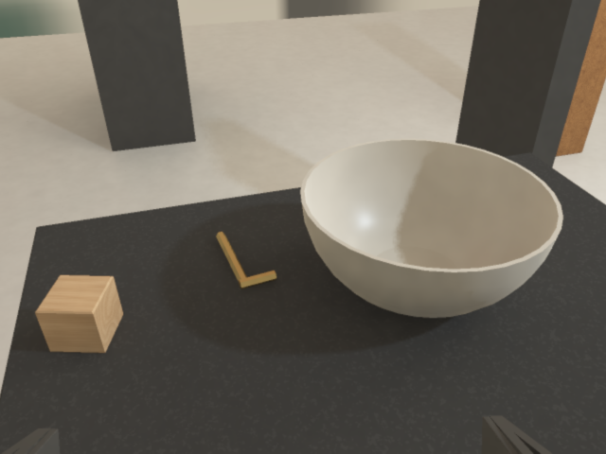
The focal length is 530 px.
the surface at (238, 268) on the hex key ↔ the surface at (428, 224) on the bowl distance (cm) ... 17.7
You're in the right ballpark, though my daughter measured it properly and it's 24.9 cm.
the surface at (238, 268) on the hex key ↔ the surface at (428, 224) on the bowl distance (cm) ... 24.9
